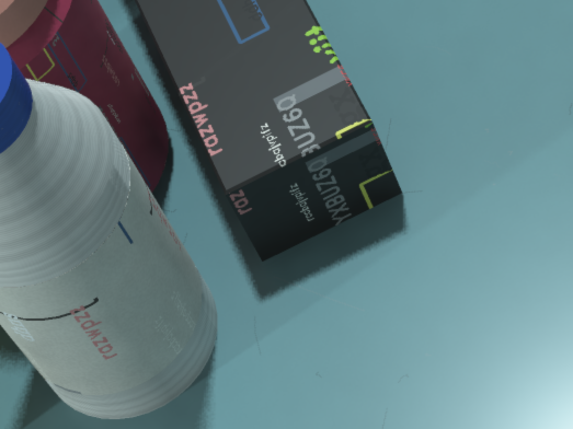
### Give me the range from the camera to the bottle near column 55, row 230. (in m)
0.483 m.

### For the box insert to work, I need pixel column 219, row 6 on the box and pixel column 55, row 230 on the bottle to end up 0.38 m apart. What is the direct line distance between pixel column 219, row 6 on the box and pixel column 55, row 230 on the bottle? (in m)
0.118 m.

